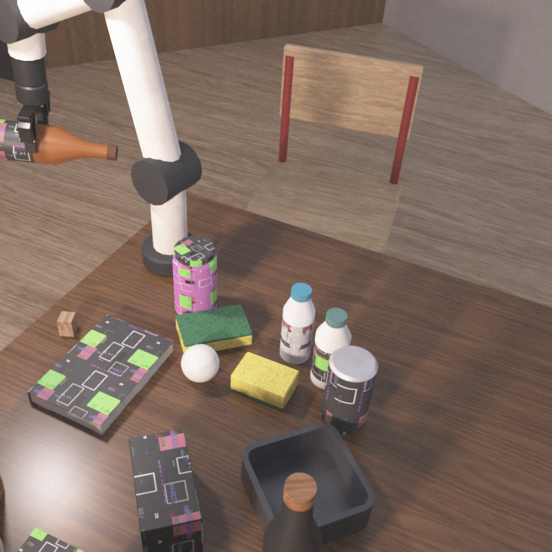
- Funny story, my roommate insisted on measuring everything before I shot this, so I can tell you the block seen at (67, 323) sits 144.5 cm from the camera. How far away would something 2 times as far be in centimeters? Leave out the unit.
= 289
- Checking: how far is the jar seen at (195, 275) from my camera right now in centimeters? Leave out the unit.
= 143.8
